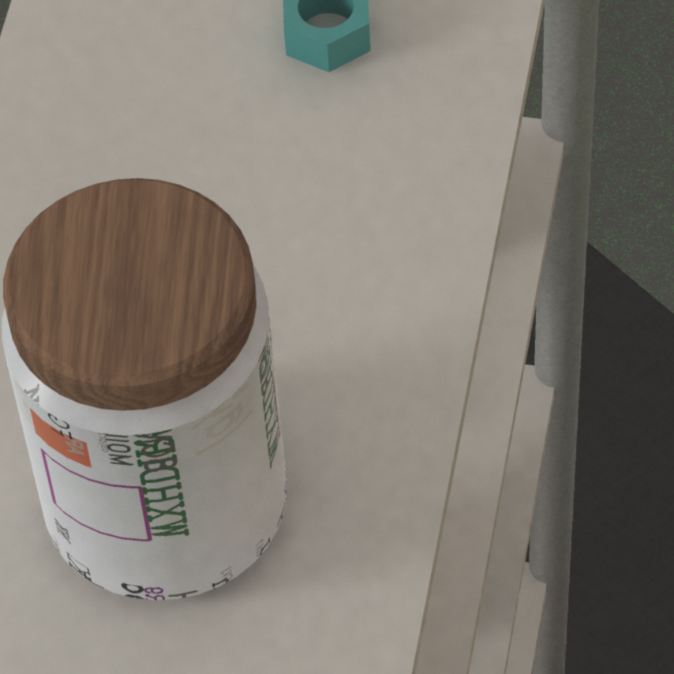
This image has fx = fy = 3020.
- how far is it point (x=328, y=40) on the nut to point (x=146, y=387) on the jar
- about 207 mm
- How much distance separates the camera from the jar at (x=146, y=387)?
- about 725 mm
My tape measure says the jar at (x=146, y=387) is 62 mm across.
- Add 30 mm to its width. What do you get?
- 92 mm
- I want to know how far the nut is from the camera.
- about 857 mm
